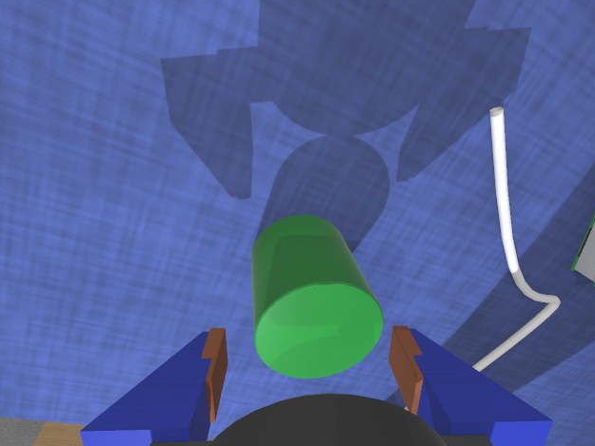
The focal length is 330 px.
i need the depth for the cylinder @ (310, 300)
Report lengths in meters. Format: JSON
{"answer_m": 0.141}

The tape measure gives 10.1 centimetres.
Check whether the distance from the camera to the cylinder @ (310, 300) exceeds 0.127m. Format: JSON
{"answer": false}

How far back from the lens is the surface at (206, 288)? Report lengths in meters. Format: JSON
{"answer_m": 0.151}

